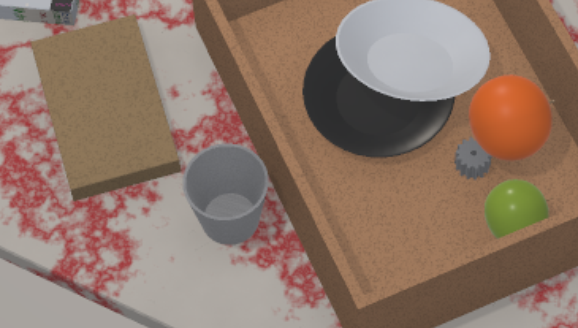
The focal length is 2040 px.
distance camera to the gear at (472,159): 6.5 feet.
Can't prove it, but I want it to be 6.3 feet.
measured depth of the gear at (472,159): 6.5 feet.
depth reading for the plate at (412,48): 6.7 feet.
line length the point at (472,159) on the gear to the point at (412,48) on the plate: 0.4 feet.
